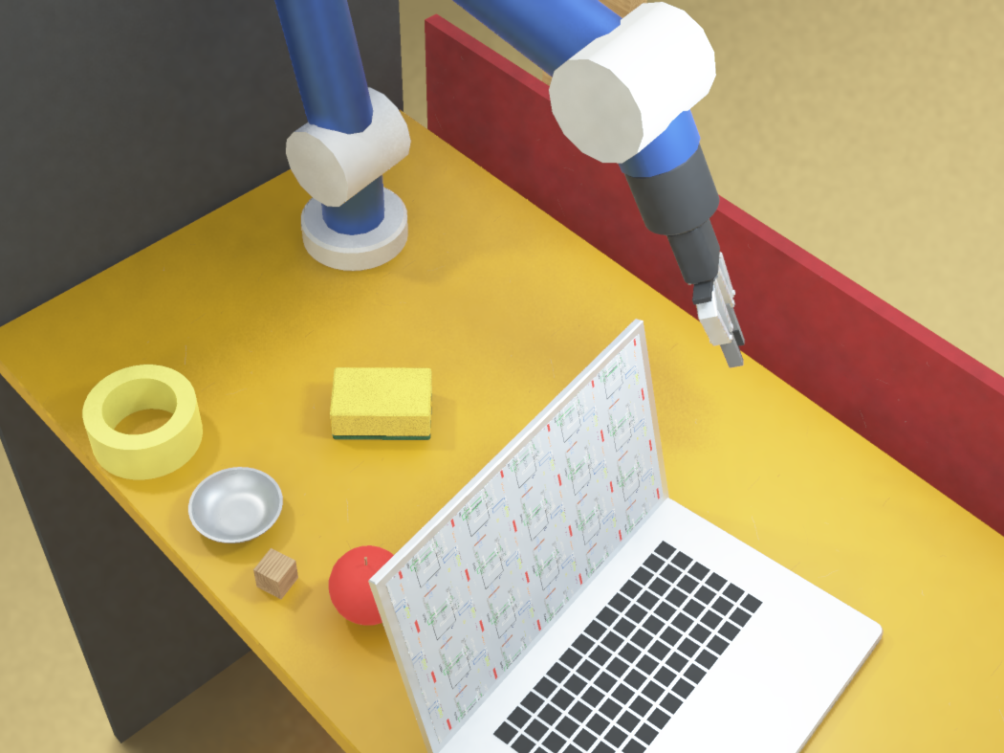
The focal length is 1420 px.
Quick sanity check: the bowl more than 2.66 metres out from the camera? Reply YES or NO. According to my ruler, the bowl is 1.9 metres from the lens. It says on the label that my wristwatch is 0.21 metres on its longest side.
NO
